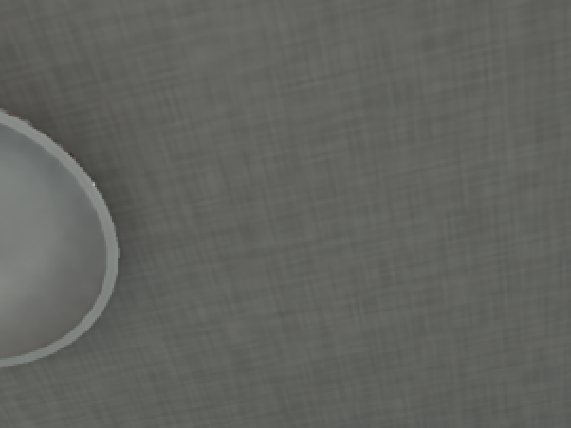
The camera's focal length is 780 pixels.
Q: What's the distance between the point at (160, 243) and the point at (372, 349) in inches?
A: 3.3 inches.
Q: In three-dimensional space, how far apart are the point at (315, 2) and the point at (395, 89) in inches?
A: 1.3 inches.
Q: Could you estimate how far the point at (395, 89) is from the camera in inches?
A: 8.5 inches.
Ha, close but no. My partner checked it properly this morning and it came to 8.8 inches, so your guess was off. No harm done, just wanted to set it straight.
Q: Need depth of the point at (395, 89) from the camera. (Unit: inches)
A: 8.8 inches.
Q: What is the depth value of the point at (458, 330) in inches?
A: 10.7 inches.
